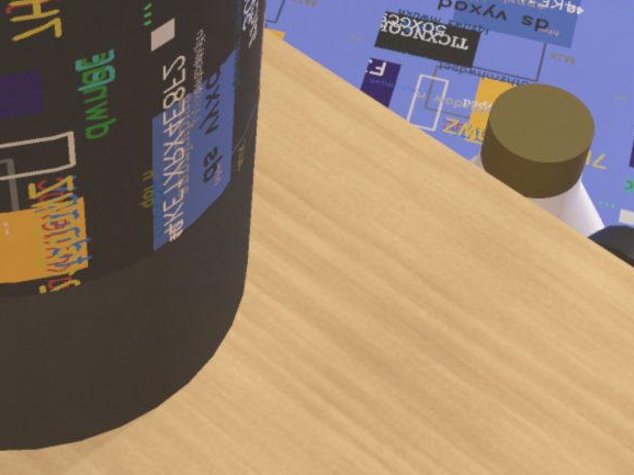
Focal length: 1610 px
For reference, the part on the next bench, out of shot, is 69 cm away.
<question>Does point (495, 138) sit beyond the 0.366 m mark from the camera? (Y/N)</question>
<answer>Y</answer>
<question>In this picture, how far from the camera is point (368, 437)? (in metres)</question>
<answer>Approx. 0.249 m</answer>
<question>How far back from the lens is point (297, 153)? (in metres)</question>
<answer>Approx. 0.283 m</answer>
